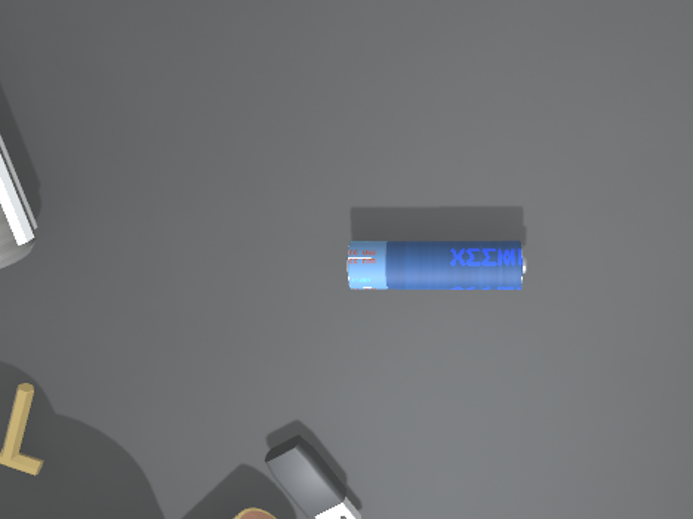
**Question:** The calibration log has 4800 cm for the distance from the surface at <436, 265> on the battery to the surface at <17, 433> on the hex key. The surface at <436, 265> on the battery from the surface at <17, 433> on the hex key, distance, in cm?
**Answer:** About 15.8 cm, going by the photo. Is 4800 cm a typo?

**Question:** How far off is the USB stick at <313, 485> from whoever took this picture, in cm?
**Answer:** About 27.4 cm.

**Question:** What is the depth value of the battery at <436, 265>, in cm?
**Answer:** About 22.9 cm.

